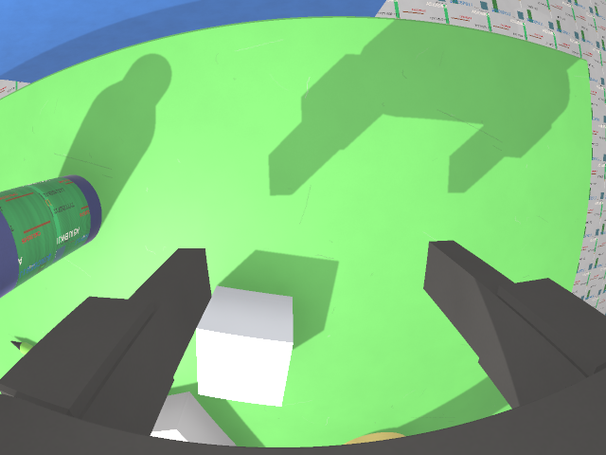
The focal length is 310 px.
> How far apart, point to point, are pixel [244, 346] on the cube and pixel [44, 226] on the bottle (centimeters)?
13.1cm
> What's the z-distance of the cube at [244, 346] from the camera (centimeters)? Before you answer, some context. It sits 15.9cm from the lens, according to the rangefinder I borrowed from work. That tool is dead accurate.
15.9cm
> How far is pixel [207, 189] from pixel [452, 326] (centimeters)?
21.2cm
